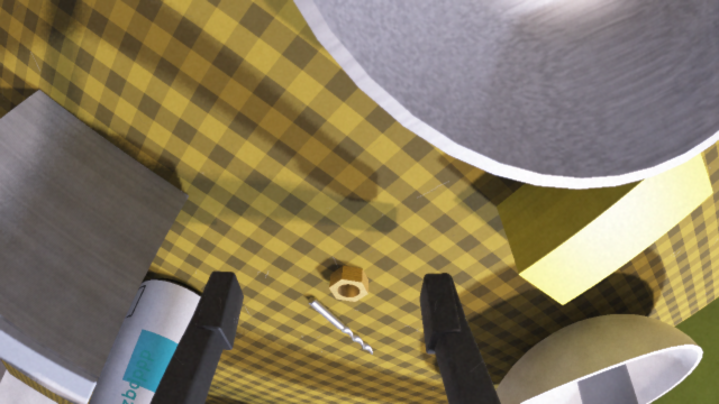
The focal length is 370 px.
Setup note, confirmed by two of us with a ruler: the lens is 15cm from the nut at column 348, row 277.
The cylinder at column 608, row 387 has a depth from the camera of 15.5cm.
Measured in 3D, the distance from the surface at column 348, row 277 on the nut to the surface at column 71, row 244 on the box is 10.6cm.
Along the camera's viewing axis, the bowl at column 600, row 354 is 13.3cm out.
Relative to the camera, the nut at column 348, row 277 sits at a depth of 15cm.
